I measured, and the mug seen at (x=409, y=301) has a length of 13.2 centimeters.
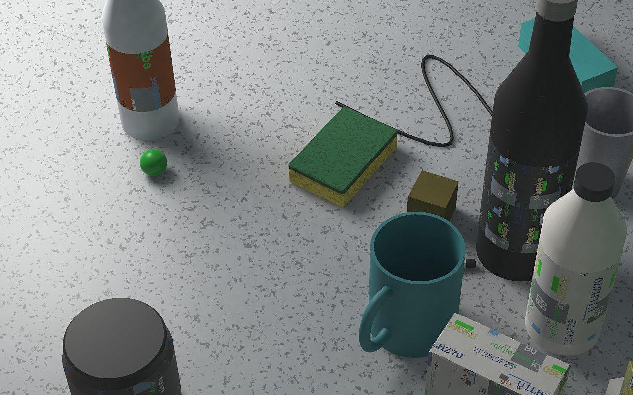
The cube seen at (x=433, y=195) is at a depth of 118.7 centimeters.
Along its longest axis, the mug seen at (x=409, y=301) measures 13.2 centimeters.
